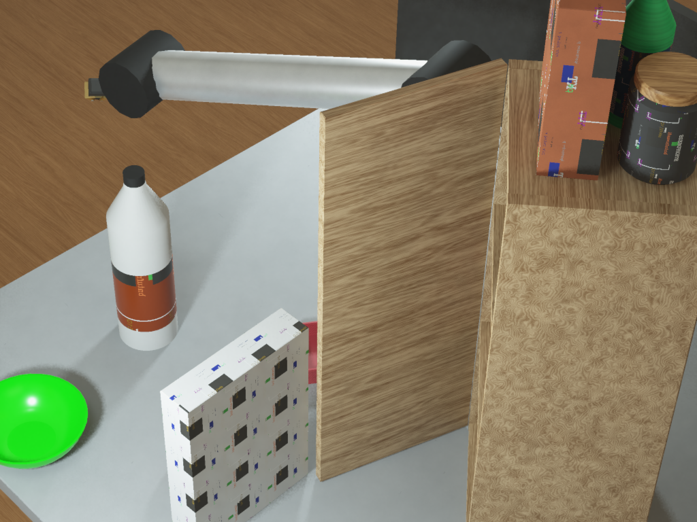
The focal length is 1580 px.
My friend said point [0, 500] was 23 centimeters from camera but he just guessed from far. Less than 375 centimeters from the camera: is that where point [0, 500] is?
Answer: Yes
